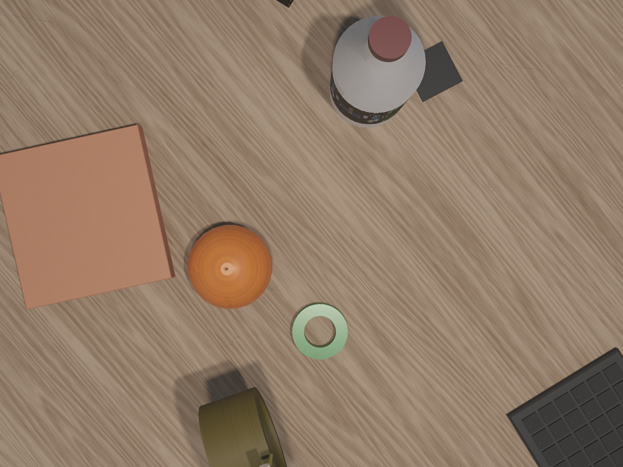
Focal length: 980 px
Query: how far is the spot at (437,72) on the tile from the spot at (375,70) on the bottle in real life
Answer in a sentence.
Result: It comes to 251 mm.
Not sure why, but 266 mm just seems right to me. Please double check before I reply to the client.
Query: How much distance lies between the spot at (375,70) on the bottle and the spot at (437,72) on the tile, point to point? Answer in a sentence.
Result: I get 251 mm.
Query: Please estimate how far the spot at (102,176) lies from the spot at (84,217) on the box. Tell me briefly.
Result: 44 mm
